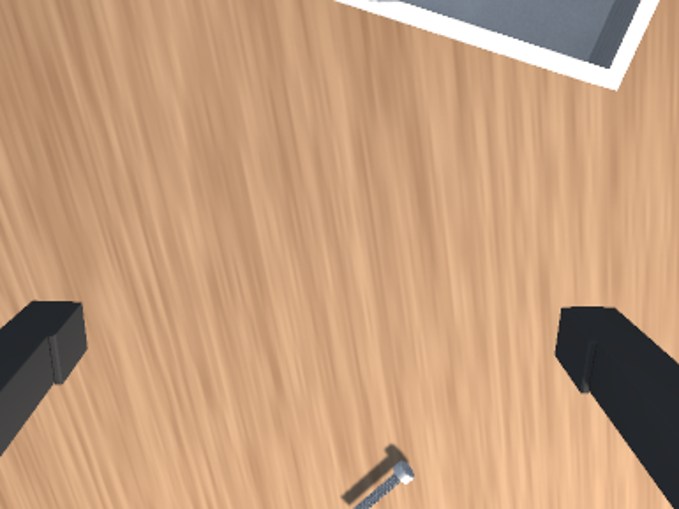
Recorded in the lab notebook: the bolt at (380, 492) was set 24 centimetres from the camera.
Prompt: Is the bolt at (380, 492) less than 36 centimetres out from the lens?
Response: Yes.

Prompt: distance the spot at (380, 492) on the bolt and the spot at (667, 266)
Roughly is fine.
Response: 12 centimetres.

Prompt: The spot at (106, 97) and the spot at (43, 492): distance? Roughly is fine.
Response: 15 centimetres.

